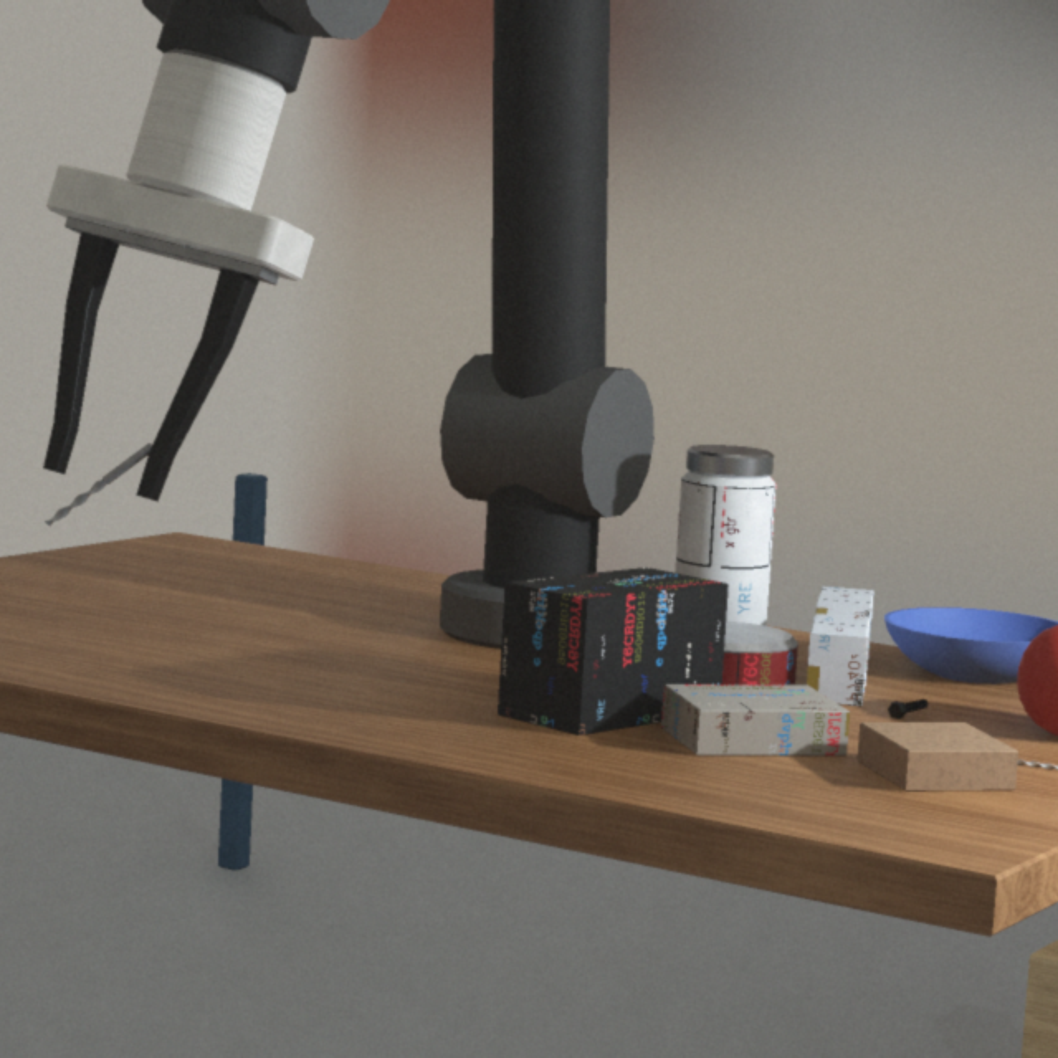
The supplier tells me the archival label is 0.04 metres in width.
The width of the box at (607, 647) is 0.13 metres.
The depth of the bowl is 1.89 metres.
